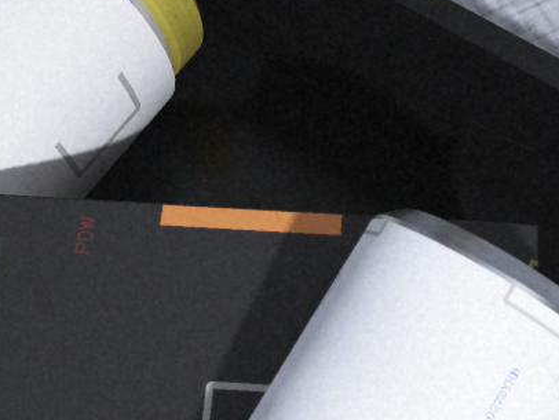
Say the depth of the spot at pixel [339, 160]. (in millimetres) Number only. 342
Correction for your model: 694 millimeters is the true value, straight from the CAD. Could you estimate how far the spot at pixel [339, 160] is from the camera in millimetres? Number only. 694
